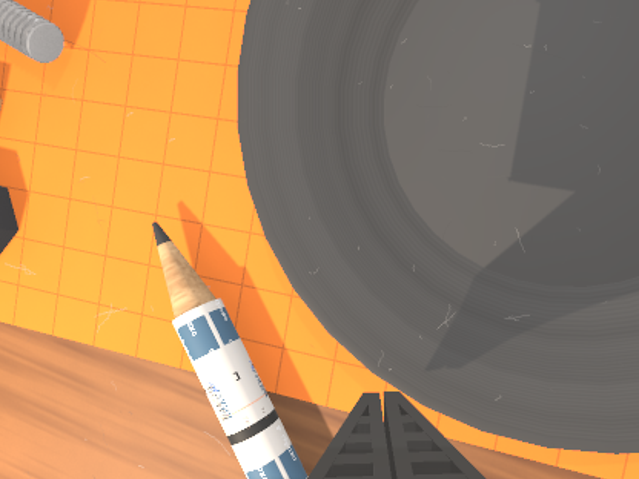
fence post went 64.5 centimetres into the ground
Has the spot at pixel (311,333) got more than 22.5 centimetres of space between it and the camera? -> No
